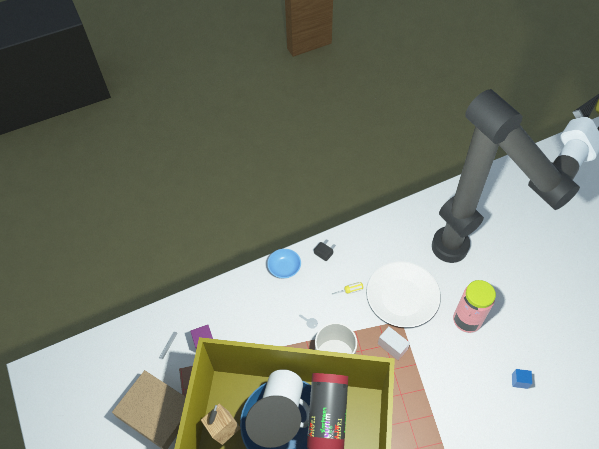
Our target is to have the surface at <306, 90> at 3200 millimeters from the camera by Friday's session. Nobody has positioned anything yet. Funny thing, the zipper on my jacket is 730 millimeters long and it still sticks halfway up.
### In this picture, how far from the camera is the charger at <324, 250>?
1475 millimeters

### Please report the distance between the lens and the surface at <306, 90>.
2755 millimeters

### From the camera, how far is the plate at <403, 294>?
1430 millimeters

